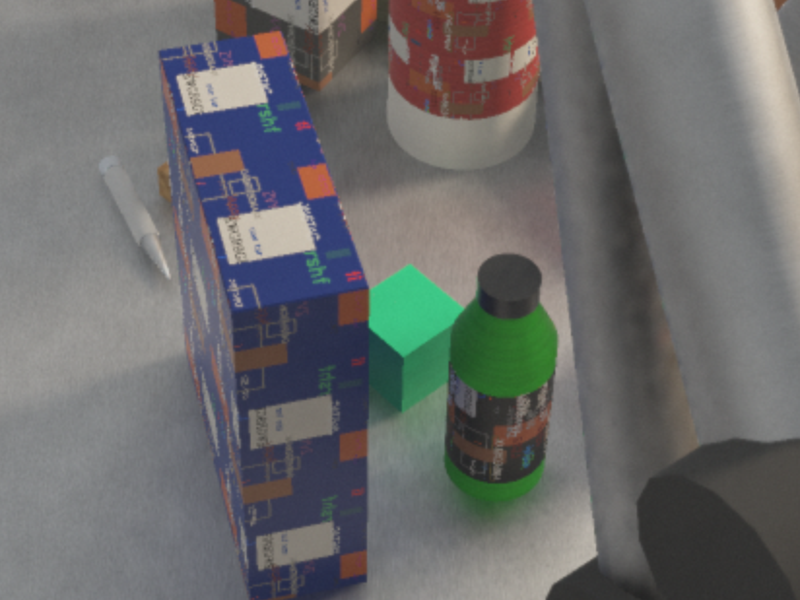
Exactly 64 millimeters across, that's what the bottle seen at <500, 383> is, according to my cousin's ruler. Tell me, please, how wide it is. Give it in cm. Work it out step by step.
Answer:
Actual span ≈ 6.4 cm (from the question)
So the width is 6.4 cm.
